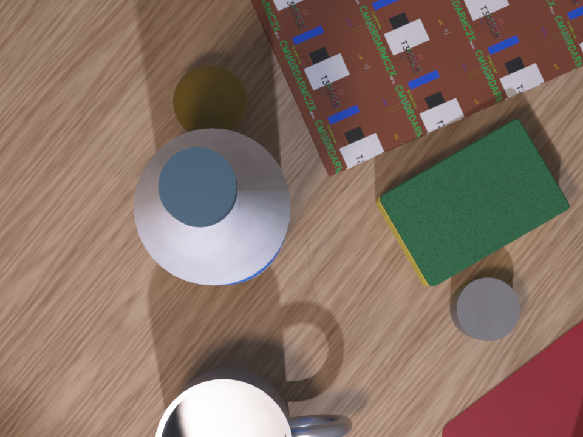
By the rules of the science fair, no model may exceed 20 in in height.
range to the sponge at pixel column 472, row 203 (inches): 27.9
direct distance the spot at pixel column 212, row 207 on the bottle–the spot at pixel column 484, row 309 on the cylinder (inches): 12.5
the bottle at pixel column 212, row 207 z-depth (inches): 17.3
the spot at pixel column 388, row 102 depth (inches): 29
